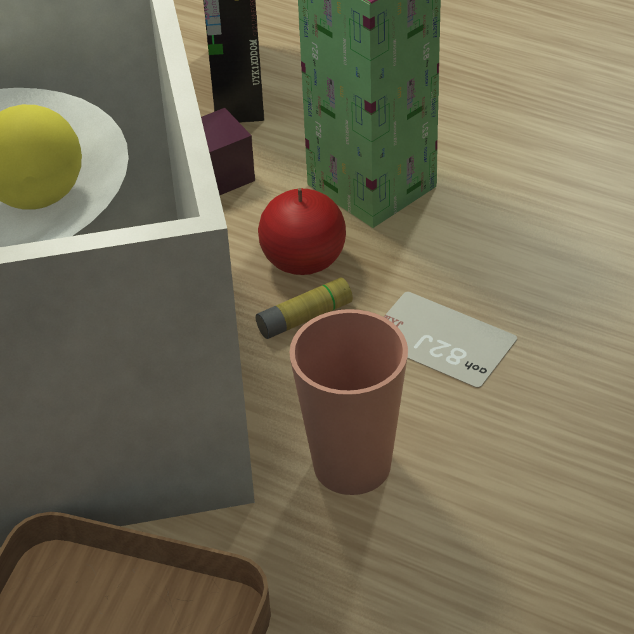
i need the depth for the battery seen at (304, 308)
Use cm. 105.8 centimeters
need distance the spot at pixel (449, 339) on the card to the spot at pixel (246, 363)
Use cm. 13.4 centimeters
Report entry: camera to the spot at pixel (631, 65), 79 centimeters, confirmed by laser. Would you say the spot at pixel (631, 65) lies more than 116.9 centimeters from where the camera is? No
